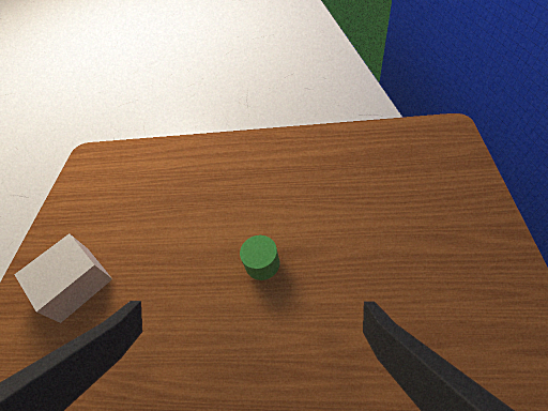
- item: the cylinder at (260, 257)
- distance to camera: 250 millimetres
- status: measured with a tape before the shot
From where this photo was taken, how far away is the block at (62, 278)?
Approx. 254 millimetres

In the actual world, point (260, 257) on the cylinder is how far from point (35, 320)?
Approx. 193 millimetres

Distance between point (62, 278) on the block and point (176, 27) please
Approx. 468 millimetres

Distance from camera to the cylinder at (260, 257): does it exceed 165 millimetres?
Yes

